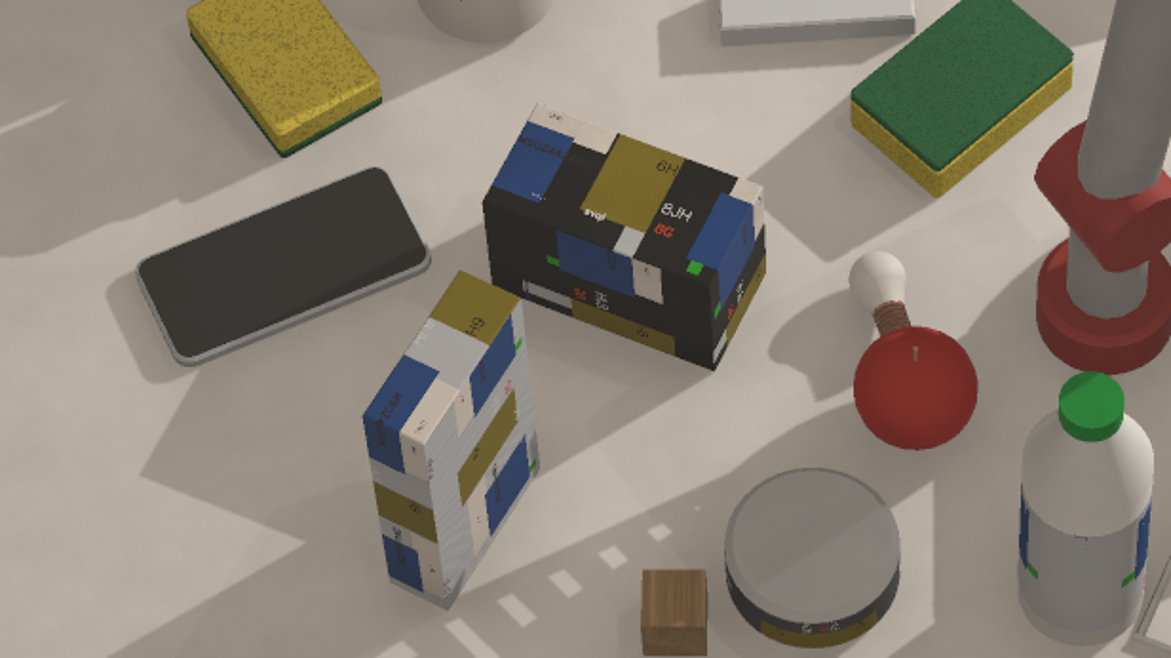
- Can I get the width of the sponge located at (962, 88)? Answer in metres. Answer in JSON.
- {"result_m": 0.07}
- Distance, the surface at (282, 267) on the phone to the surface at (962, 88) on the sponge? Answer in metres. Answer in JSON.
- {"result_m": 0.36}
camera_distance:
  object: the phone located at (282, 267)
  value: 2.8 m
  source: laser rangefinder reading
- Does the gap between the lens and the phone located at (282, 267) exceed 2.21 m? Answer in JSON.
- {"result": true}
